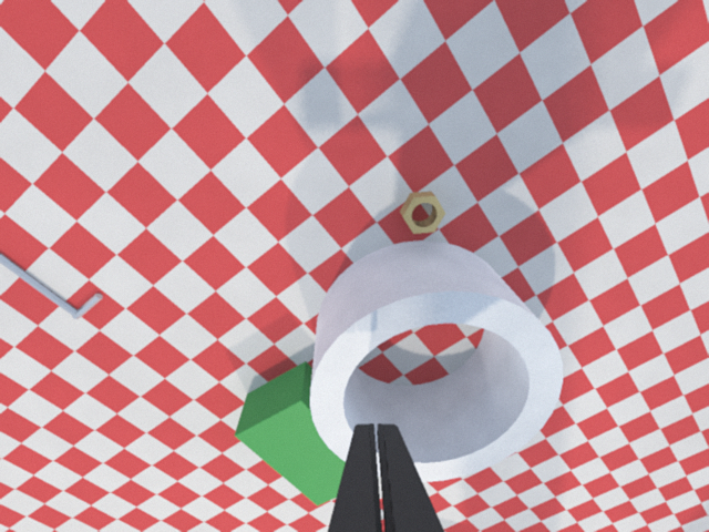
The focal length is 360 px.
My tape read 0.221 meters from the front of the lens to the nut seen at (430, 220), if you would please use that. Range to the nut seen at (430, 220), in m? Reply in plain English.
No need to estimate: it's 0.221 meters.

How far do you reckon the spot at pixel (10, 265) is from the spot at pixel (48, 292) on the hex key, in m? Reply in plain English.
It comes to 0.025 meters.

